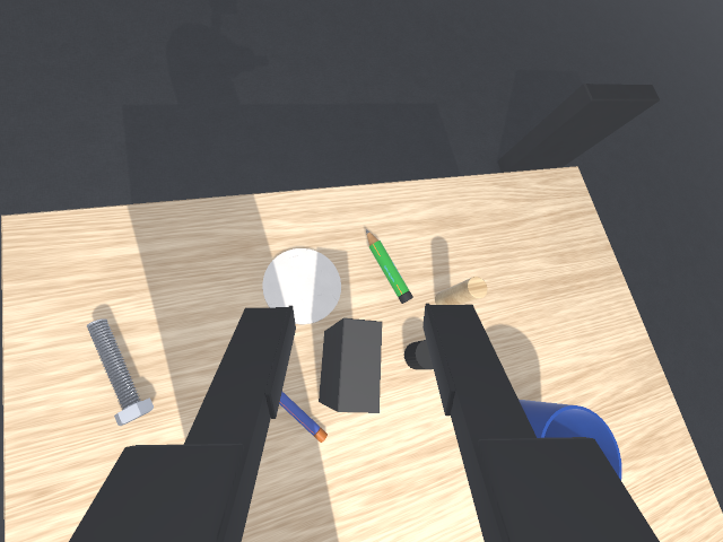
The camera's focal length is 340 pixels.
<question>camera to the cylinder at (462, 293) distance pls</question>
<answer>About 360 millimeters from the camera.</answer>
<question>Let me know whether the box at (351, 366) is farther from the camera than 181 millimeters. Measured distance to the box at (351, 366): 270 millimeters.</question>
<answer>Yes</answer>
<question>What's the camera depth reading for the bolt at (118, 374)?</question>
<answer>The camera is 293 millimeters from the bolt at (118, 374).</answer>
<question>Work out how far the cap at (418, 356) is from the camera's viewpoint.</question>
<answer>It's 356 millimeters away.</answer>
